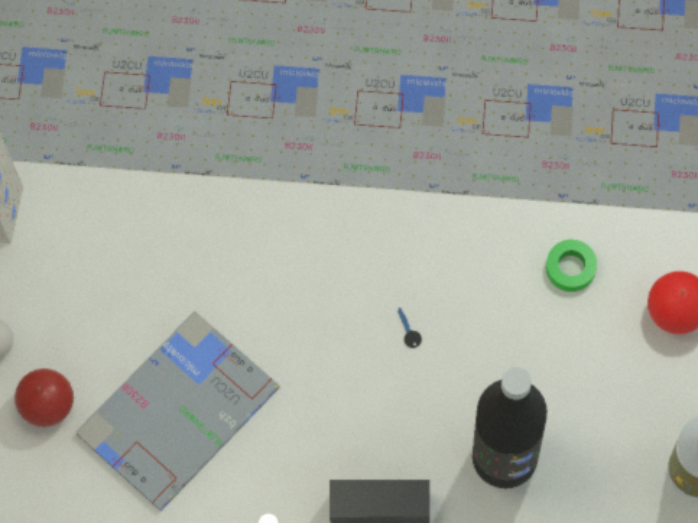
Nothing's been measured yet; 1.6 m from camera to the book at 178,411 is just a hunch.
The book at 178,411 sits 2.67 m from the camera.
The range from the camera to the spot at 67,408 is 2.64 m.
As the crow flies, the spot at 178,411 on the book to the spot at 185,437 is 0.03 m.
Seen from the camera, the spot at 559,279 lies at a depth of 2.7 m.
